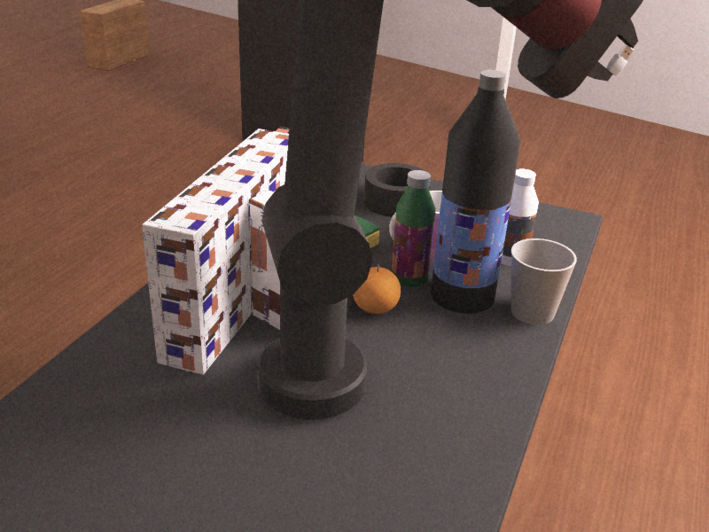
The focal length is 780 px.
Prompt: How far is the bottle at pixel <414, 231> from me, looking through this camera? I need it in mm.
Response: 1038

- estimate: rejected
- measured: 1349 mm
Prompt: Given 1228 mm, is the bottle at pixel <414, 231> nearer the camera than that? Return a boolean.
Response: false

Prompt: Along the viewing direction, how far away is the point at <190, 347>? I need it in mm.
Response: 1152

